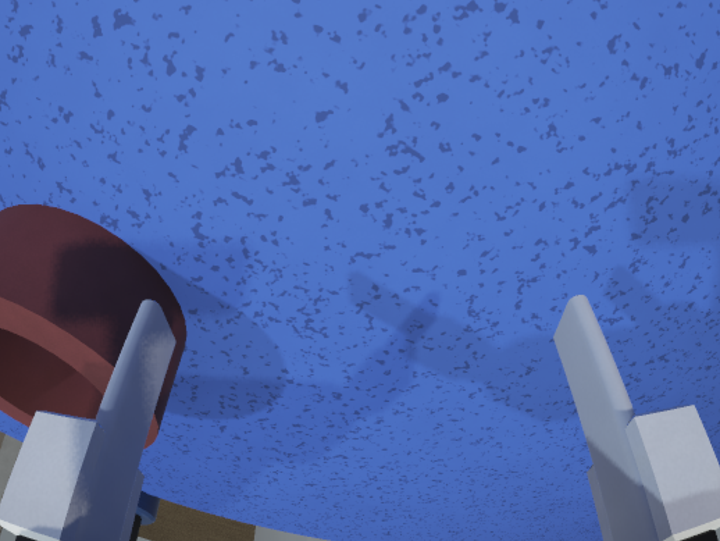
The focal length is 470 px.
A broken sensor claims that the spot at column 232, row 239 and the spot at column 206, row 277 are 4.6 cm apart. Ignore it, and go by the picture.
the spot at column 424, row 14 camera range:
10.9 cm
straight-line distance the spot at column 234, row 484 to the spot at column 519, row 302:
26.9 cm
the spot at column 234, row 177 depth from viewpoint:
14.5 cm
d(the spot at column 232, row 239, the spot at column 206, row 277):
2.4 cm
